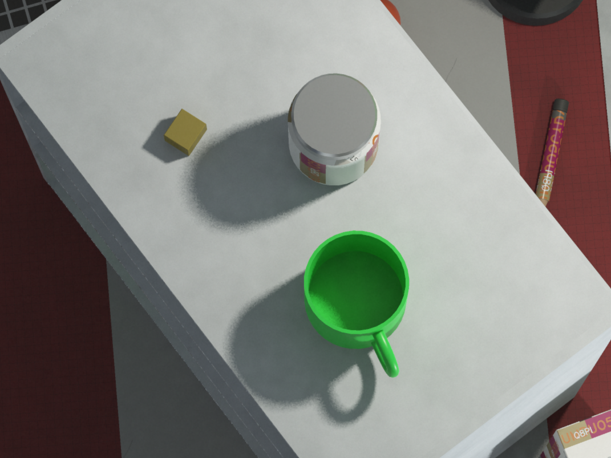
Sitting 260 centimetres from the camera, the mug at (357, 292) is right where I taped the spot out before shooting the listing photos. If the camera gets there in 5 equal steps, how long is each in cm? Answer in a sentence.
It works out to 52 centimetres.
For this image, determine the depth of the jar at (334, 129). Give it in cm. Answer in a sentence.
Measured from the camera, the jar at (334, 129) is 252 centimetres away.
